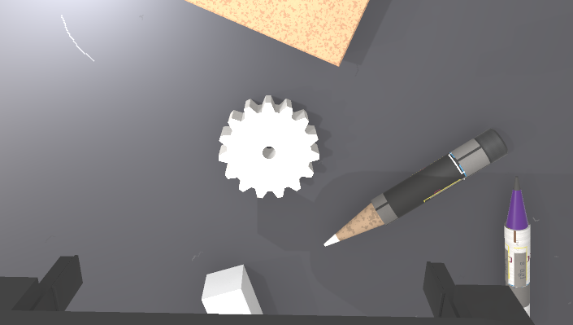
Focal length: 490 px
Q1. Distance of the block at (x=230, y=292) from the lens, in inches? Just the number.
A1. 10.4

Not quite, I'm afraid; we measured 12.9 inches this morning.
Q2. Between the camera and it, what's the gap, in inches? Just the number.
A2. 12.9

